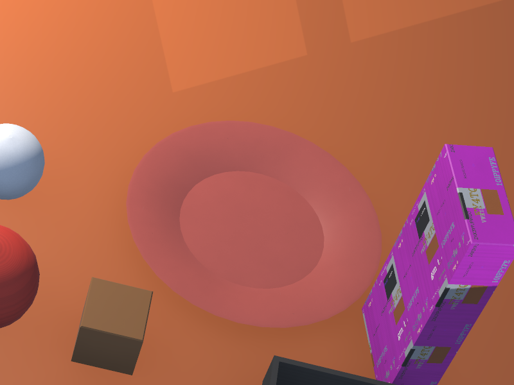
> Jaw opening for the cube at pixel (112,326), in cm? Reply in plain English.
Roughly 4.4 cm.
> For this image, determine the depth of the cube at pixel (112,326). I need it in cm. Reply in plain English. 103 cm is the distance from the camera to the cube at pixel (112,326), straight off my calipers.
It's 103 cm, as stated.
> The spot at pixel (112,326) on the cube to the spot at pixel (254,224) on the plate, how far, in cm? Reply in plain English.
18.3 cm
